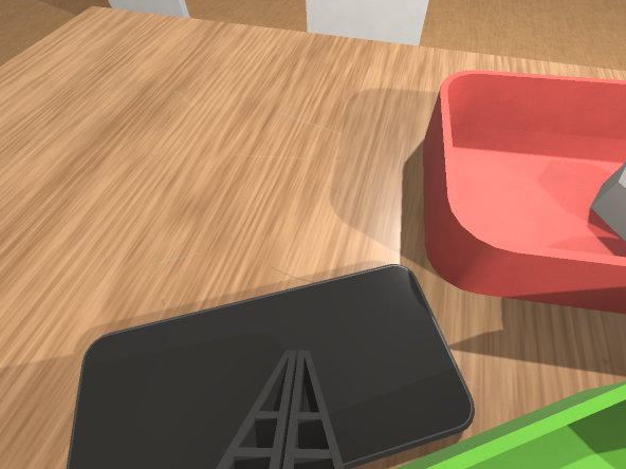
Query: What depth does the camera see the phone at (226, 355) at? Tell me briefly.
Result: It's about 5.1in away.
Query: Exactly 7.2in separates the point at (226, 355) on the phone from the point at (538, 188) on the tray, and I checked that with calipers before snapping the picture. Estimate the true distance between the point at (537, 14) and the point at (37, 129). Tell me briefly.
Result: Straight line: 113.2in.
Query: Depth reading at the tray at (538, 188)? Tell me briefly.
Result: Depth: 6.9in.
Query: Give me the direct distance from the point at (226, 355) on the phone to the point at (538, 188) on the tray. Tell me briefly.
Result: Using the given value, 7.2in.
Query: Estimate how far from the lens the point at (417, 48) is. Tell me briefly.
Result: That's 10.6in.
